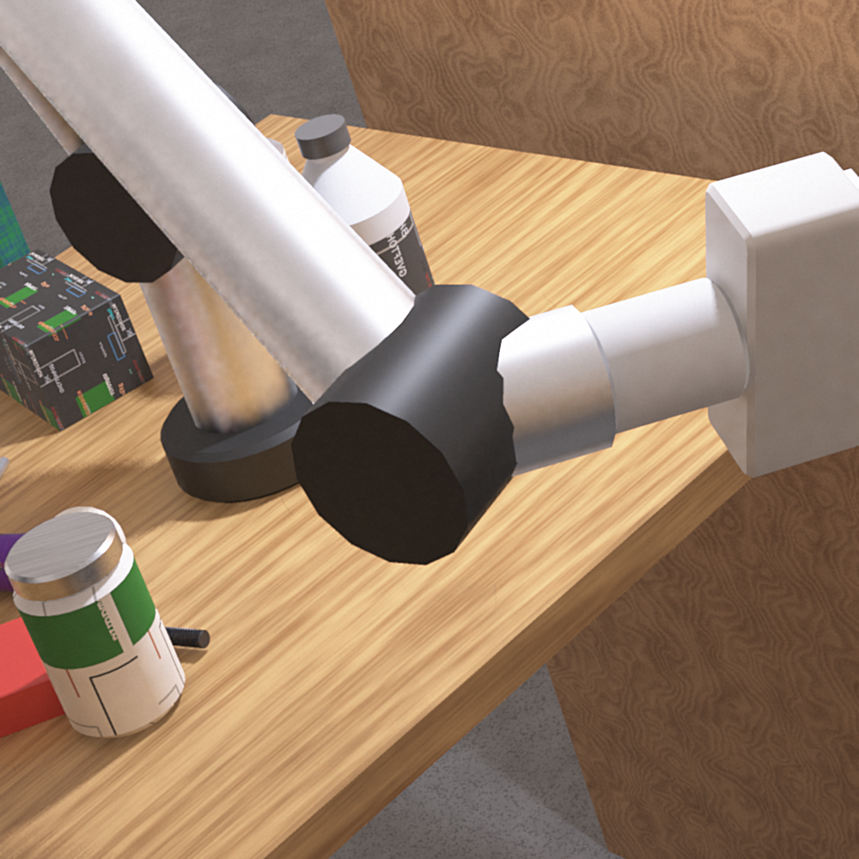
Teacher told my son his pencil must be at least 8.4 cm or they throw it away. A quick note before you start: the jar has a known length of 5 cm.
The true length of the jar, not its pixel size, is 5 cm.
